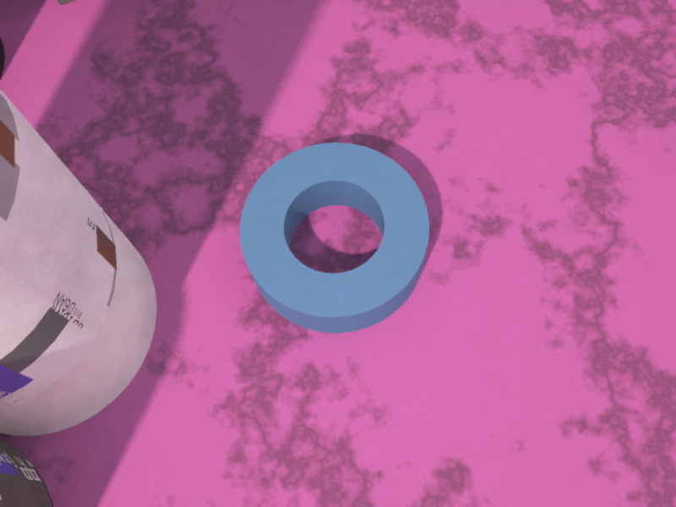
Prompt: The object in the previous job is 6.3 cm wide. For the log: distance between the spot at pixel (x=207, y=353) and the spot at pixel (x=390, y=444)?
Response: 6.6 cm

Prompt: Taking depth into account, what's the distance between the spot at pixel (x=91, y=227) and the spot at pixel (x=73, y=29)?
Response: 13.3 cm

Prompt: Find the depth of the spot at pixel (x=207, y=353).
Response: 23 cm

